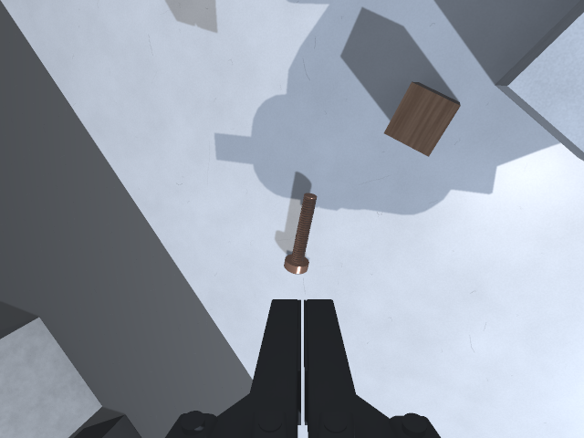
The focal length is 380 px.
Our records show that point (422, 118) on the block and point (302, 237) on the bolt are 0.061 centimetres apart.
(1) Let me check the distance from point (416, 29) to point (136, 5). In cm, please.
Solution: 16.6 centimetres
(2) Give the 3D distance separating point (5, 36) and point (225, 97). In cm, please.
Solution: 167.8 centimetres
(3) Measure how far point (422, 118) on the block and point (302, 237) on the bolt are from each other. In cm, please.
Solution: About 9.8 centimetres, going by the photo. Is 0.061 centimetres a typo?
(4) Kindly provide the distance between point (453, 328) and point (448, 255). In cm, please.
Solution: 4.6 centimetres
